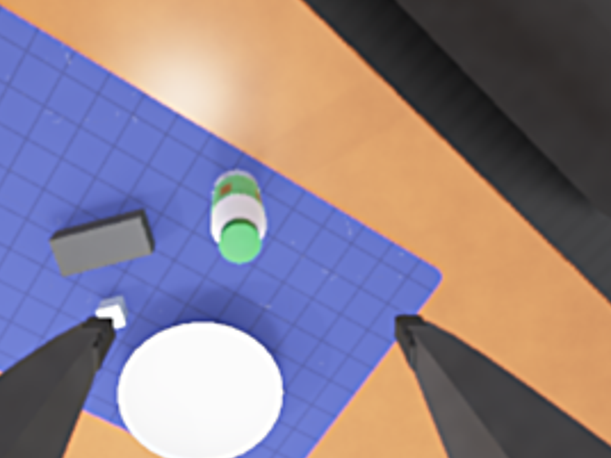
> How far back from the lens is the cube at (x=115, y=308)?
49.2 cm
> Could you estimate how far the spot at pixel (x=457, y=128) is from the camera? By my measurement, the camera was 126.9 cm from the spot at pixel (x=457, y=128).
126.9 cm
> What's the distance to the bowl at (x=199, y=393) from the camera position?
56 cm
